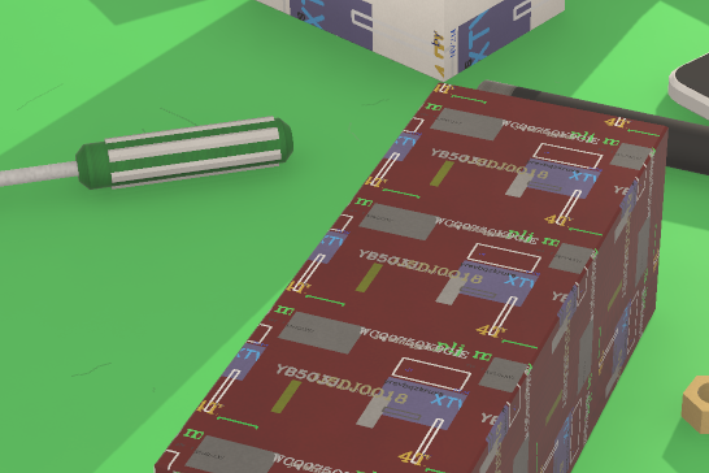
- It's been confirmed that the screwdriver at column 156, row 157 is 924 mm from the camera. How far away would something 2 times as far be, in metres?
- It works out to 1.848 meters.
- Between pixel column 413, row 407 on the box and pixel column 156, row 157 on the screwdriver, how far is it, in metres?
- A straight line from pixel column 156, row 157 on the screwdriver to pixel column 413, row 407 on the box would be 0.27 meters long.
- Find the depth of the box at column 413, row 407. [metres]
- Seen from the camera, the box at column 413, row 407 lies at a depth of 0.685 meters.
